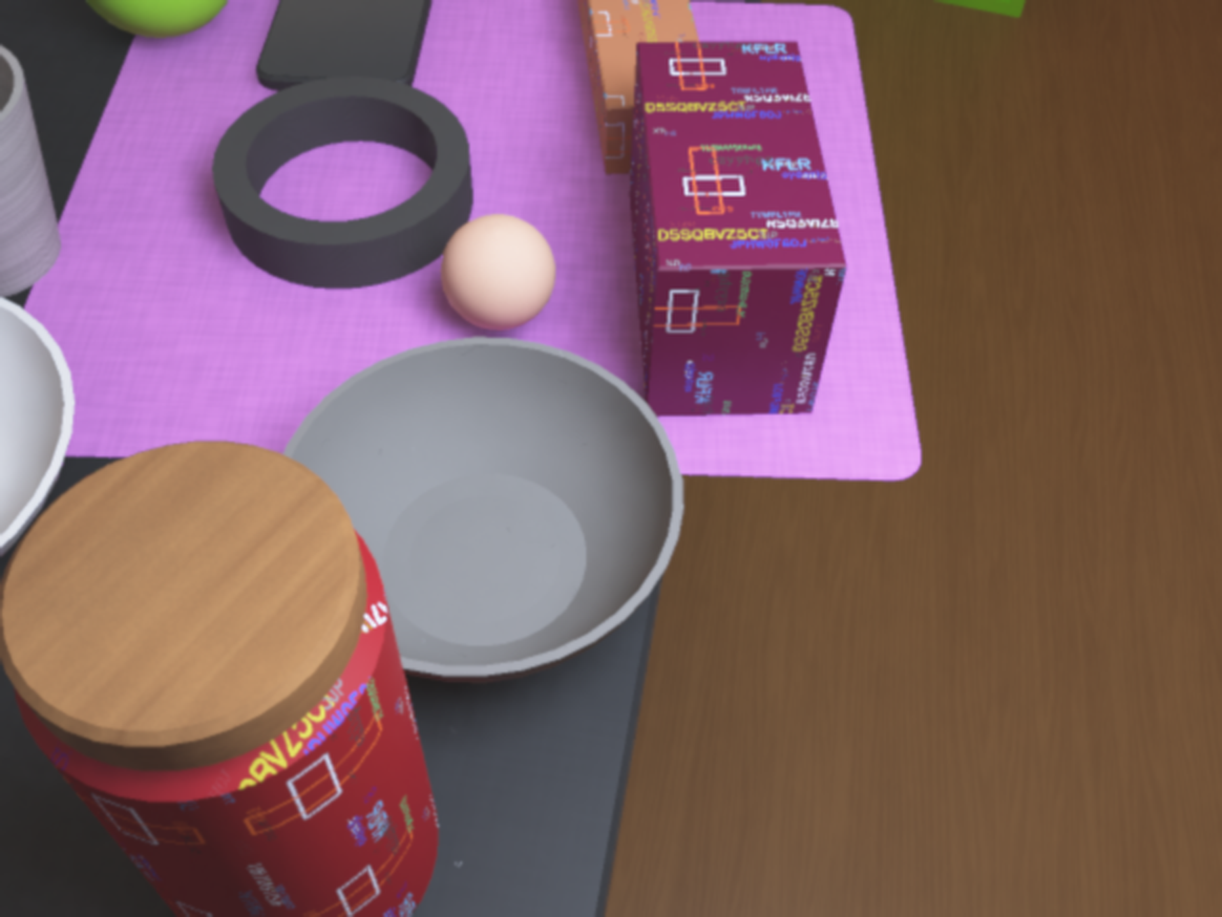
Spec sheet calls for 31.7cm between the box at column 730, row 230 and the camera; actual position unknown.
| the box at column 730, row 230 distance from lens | 41cm. |
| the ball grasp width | 4.1cm. |
